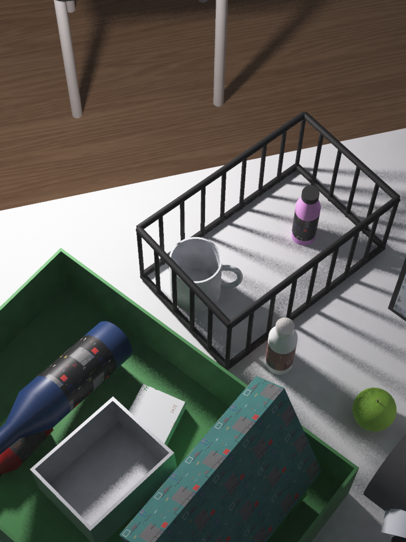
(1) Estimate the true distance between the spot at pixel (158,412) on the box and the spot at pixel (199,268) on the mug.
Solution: 0.29 m.
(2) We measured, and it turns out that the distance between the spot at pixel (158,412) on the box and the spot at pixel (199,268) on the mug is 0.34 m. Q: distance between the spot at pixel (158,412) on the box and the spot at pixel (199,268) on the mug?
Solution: 0.34 m.
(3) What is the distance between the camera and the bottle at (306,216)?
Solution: 2.08 m.
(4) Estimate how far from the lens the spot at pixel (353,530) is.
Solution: 1.88 m.
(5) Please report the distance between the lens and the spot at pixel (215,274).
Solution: 2 m.
